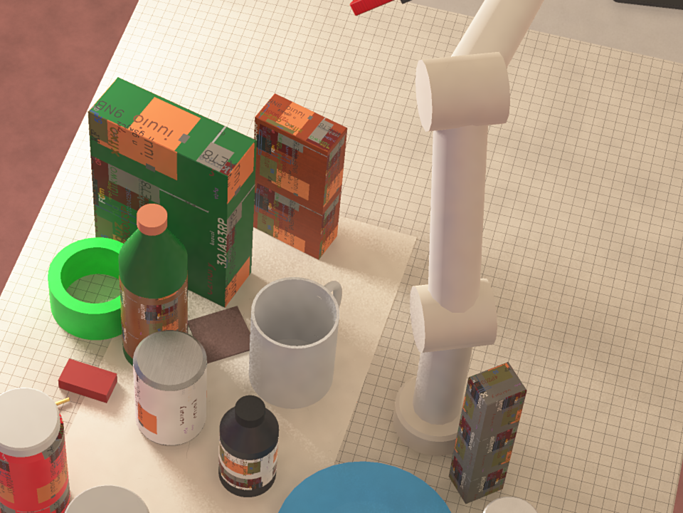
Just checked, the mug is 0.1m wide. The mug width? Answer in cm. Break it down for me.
True size = 10.0 cm, as given
Answer: 10.0 cm
